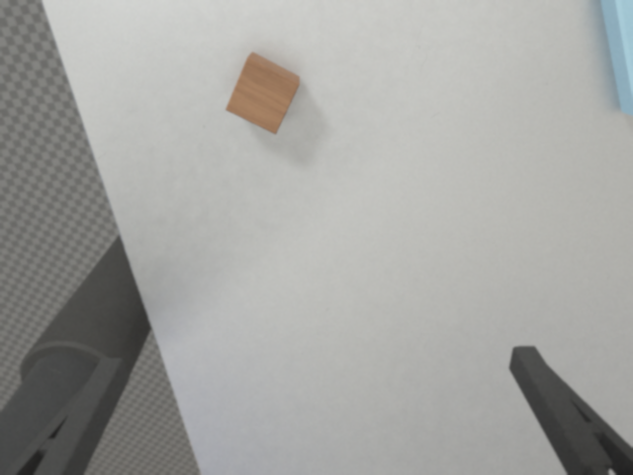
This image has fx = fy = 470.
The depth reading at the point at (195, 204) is 373 millimeters.
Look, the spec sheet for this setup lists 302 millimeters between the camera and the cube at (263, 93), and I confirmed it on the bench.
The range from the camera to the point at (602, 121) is 354 millimeters.
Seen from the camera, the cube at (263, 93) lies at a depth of 302 millimeters.
